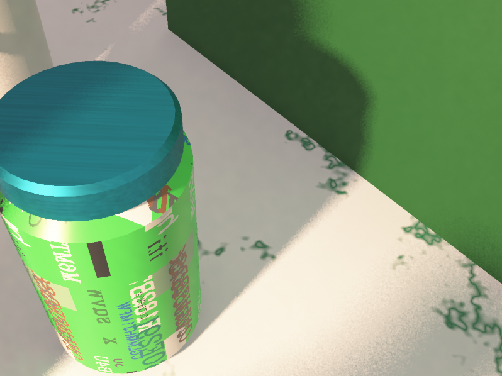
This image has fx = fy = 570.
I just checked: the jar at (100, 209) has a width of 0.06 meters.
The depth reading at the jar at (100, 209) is 0.162 meters.
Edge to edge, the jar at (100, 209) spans 0.06 meters.
